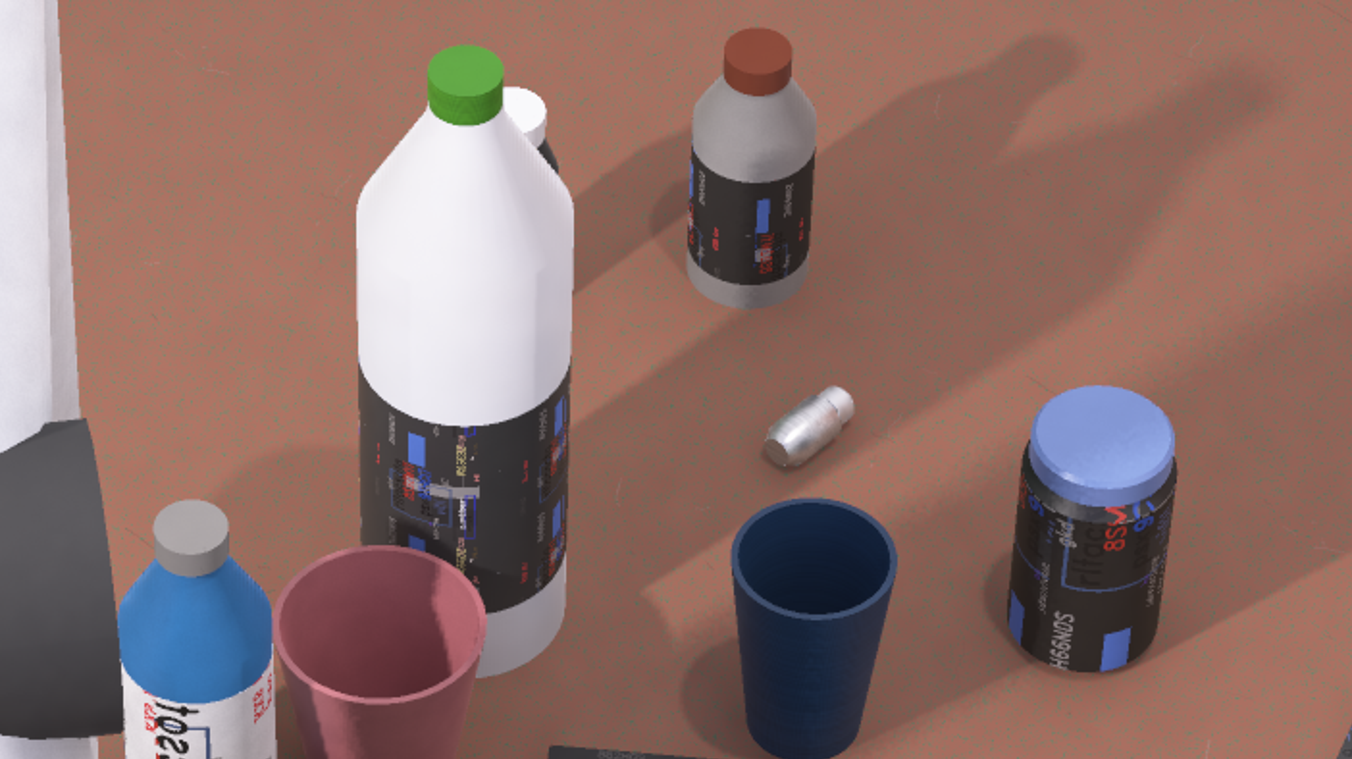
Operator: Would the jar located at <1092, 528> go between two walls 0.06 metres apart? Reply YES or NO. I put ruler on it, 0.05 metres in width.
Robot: YES
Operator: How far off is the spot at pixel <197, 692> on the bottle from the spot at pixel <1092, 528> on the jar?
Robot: 0.3 metres
